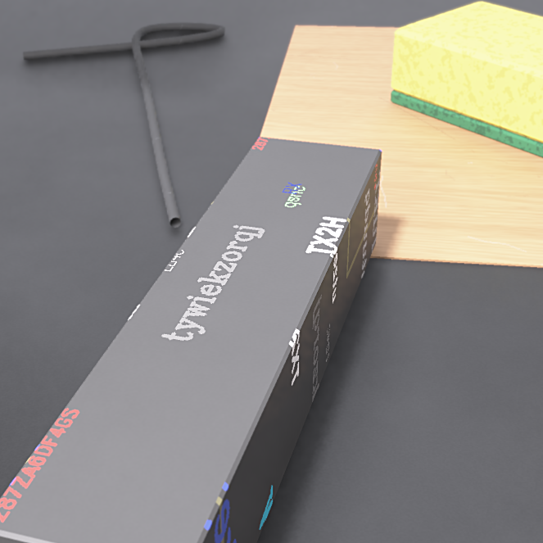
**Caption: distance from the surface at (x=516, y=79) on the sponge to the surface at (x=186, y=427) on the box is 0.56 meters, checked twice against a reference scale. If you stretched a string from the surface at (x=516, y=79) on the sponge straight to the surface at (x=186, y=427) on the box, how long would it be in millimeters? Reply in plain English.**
You said it's 560 mm.

